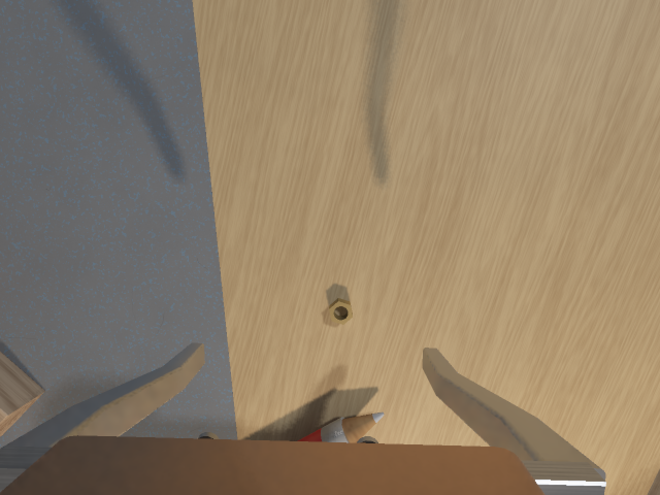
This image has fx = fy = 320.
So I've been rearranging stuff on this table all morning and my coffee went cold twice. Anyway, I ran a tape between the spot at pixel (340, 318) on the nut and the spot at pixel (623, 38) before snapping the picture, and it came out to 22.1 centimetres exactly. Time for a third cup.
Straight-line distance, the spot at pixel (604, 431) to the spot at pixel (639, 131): 18.9 centimetres.
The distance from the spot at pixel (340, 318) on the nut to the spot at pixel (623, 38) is 22.1 centimetres.
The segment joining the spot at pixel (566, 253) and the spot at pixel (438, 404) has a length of 12.4 centimetres.
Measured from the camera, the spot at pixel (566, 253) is 19.1 centimetres away.
